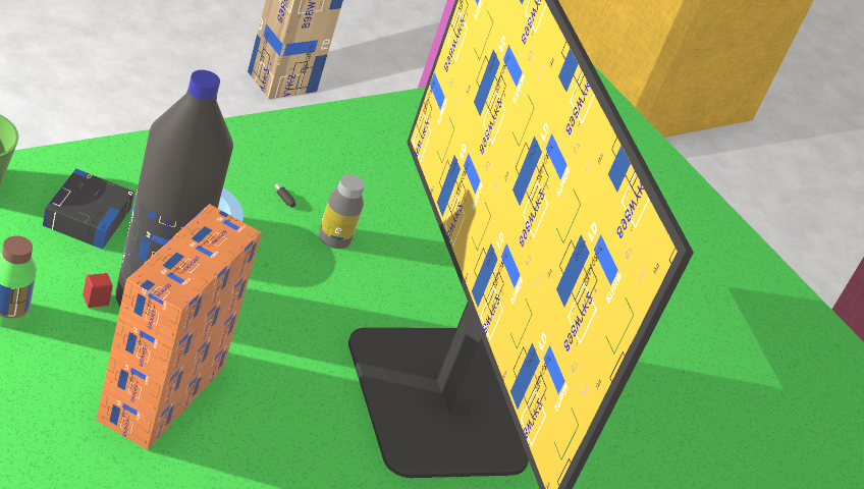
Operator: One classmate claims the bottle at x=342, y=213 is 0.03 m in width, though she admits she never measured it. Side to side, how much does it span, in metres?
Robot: 0.04 m
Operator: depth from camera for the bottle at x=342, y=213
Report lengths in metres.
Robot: 1.94 m
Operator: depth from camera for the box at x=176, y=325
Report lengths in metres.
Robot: 1.54 m
